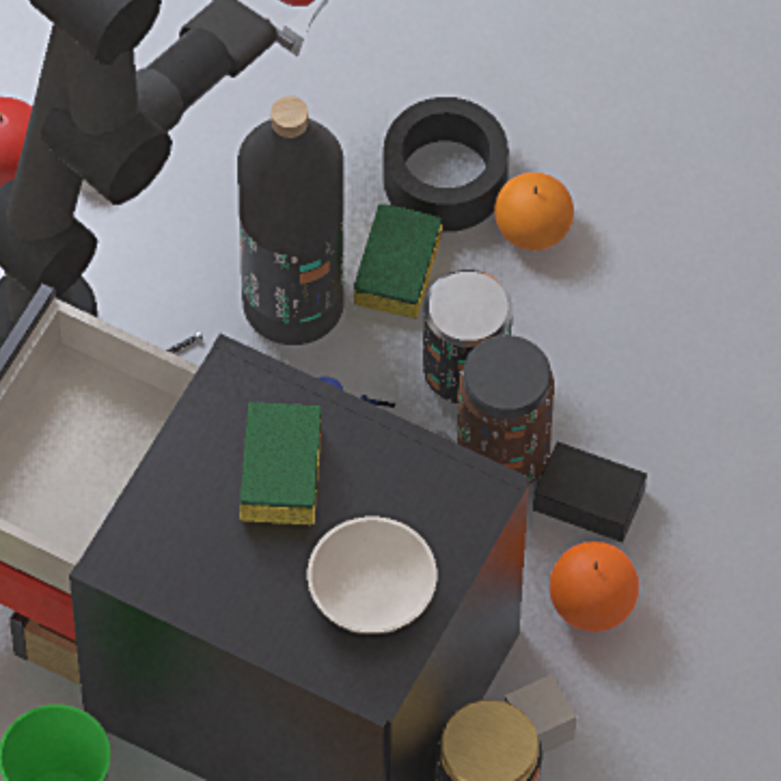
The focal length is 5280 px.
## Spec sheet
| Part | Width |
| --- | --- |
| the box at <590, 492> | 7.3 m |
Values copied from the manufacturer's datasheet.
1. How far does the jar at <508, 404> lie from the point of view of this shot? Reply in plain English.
It's roughly 4.33 m from the lens.
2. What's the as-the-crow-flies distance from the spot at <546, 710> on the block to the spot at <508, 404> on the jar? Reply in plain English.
~0.25 m
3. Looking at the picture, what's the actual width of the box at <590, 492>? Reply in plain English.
7.3 m can't be right. It looks like about 0.08 m.
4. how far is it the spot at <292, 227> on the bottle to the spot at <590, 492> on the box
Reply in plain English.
About 0.34 m apart.
